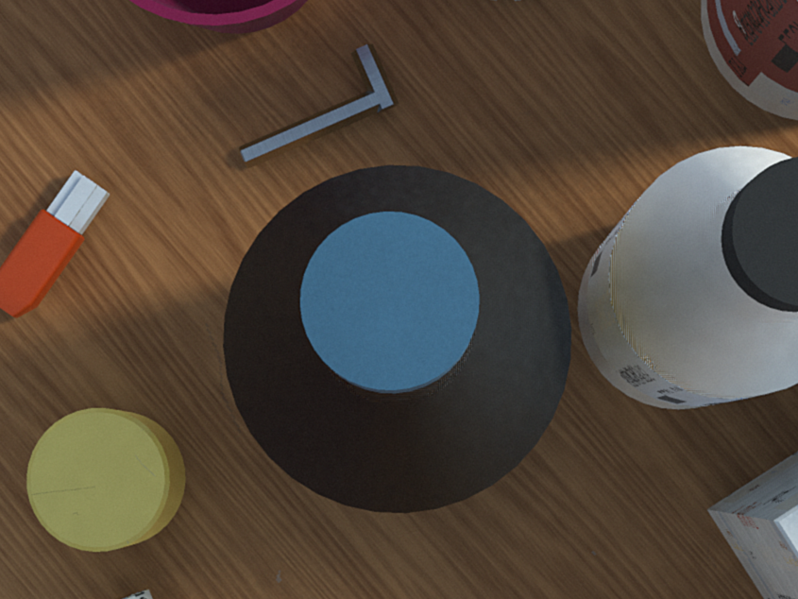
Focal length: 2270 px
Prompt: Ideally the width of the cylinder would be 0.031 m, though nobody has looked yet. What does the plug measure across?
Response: about 0.016 m

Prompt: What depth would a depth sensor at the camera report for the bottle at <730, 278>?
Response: about 0.473 m

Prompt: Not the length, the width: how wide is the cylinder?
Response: about 0.047 m

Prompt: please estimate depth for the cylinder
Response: about 0.633 m

